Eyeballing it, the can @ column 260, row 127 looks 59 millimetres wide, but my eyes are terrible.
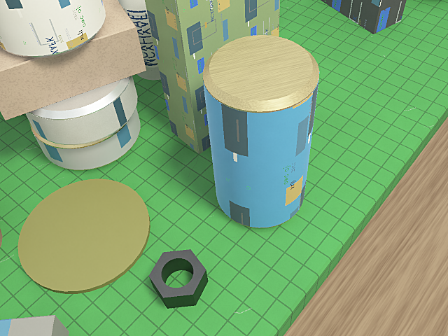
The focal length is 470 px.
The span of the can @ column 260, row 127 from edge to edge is 61 millimetres.
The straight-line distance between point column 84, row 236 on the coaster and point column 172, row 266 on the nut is 72 millimetres.
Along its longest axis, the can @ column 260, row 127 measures 131 millimetres.
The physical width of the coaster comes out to 94 millimetres.
